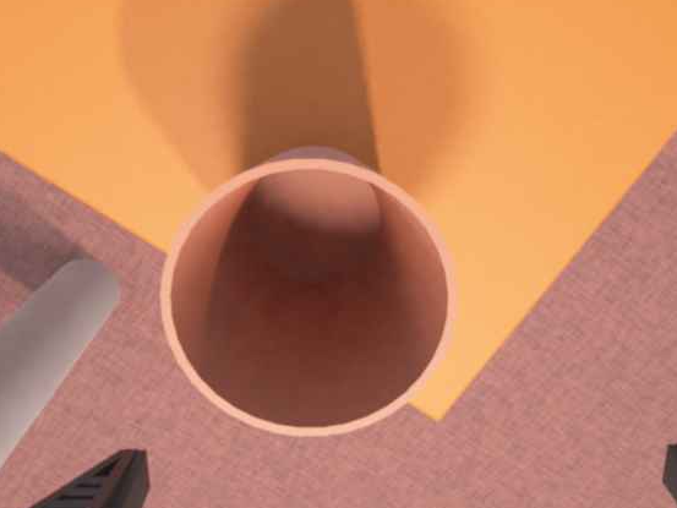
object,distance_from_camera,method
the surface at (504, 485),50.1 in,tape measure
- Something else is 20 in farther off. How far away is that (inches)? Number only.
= 70.1
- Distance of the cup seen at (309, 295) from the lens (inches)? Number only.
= 14.4
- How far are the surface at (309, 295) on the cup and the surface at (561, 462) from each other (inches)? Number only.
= 40.6
